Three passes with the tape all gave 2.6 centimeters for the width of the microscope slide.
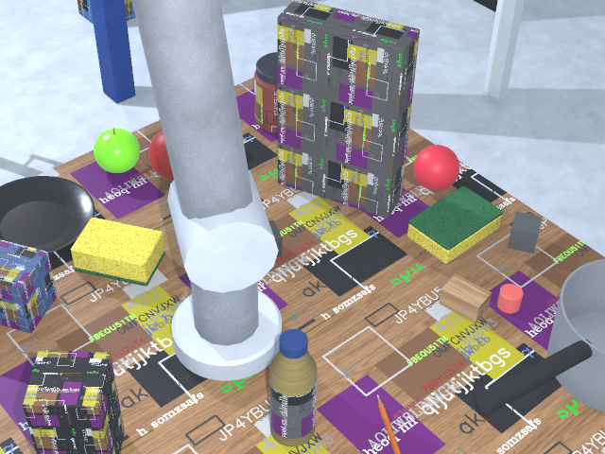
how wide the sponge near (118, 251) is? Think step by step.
Depth: about 130.7 cm
Endpoints: (112, 278), (124, 223)
Size in pixels = sqrt((124 - 112)^2 + (278 - 223)^2) = 56 px
Focal length: about 990 px
Real size = depth * size in pixels / focal length = 130.7 * 56 / 990 = 7.4 cm
